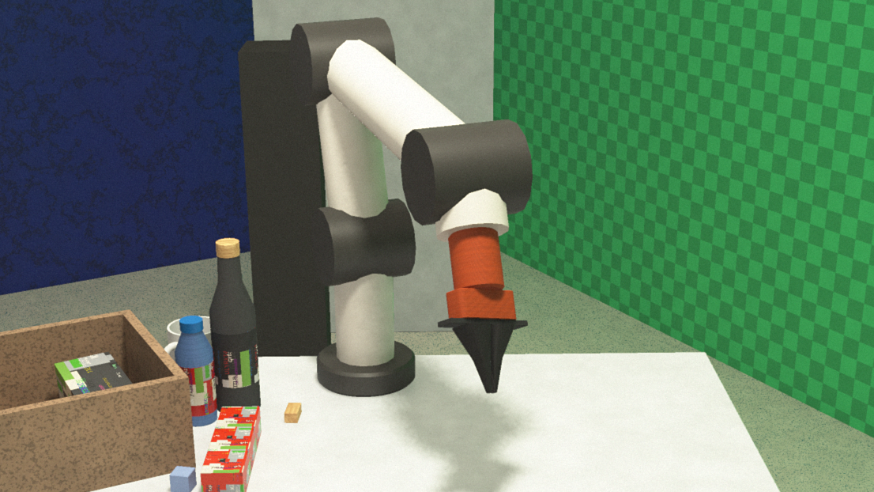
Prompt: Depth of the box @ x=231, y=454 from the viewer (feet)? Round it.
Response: 5 ft

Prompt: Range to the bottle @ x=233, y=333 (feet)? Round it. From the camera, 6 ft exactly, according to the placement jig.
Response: 6 ft

